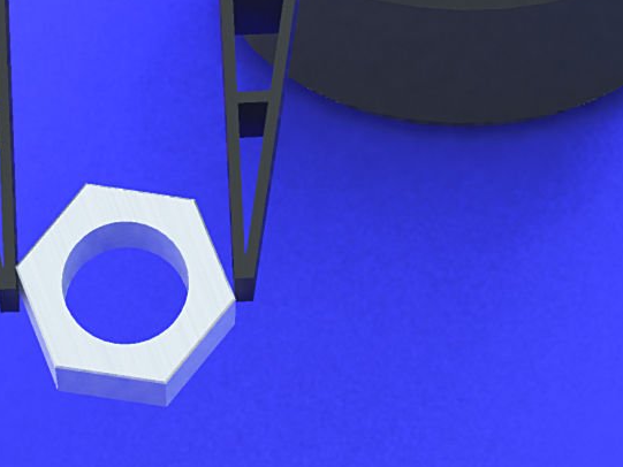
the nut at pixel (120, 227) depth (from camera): 670 mm
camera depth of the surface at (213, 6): 1008 mm
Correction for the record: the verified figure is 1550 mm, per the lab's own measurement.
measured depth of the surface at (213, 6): 1550 mm
